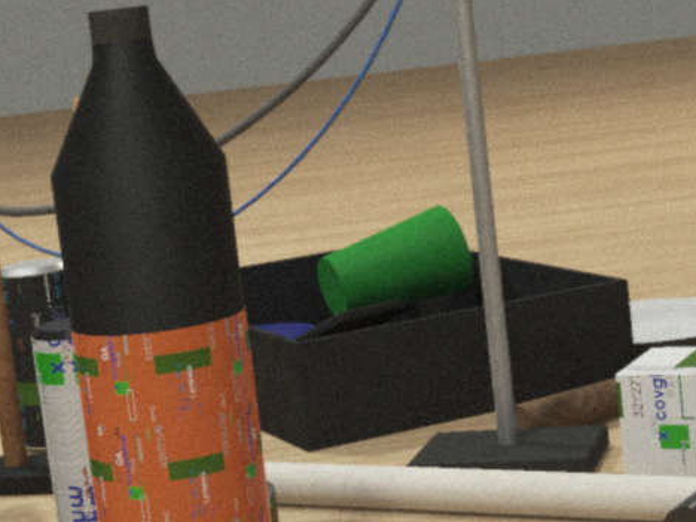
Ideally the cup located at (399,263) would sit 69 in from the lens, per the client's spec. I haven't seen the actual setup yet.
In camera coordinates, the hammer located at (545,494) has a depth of 43.8 in.
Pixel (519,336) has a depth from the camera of 55.1 in.
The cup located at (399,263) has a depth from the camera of 61.9 in.
